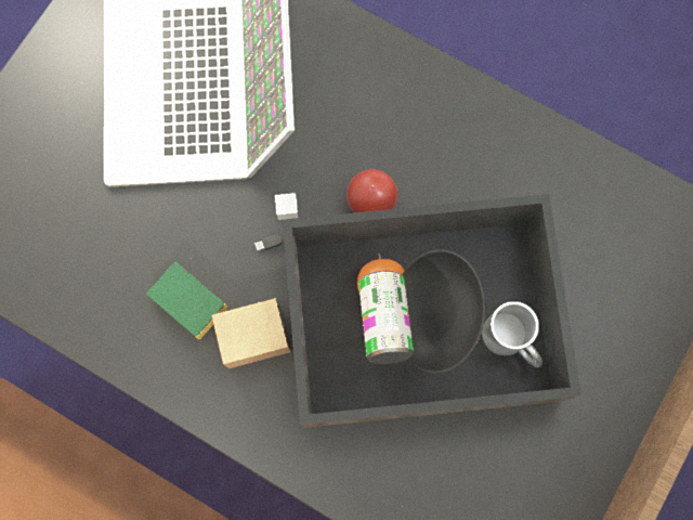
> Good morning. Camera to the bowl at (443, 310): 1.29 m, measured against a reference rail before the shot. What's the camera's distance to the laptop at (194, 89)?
That's 1.46 m.
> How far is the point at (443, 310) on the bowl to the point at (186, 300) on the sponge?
Straight line: 0.4 m.
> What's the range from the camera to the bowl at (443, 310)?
1.29 m.
